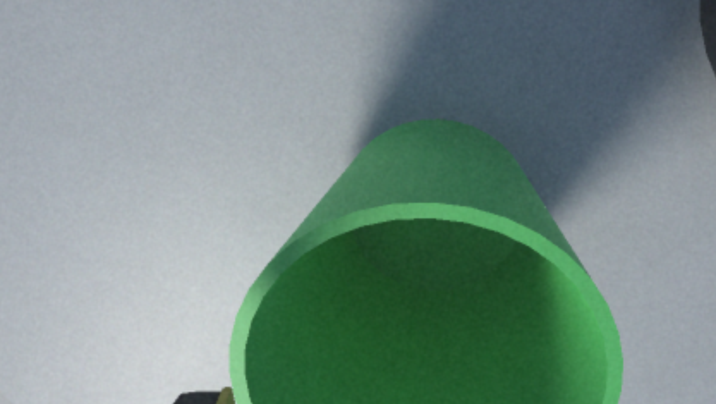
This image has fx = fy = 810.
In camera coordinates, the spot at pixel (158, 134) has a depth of 22.6 centimeters.
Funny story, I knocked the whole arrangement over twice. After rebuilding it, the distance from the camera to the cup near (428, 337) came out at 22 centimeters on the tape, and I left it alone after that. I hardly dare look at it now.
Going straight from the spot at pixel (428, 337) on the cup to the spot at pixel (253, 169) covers 6.8 centimeters.
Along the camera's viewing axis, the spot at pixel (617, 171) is 22 centimeters out.
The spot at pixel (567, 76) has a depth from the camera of 21.1 centimeters.
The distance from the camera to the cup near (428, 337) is 22 centimeters.
